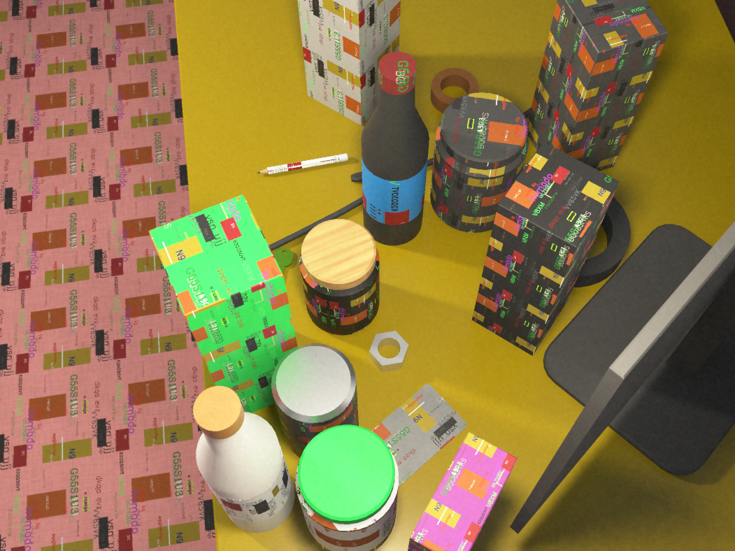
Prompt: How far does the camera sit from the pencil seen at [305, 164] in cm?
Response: 91.7 cm

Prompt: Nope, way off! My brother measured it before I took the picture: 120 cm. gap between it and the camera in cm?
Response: 120 cm

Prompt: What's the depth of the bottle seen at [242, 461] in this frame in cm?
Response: 79.1 cm

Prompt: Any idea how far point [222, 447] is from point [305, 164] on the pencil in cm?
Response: 53.3 cm

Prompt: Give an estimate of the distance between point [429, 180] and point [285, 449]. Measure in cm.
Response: 41.7 cm

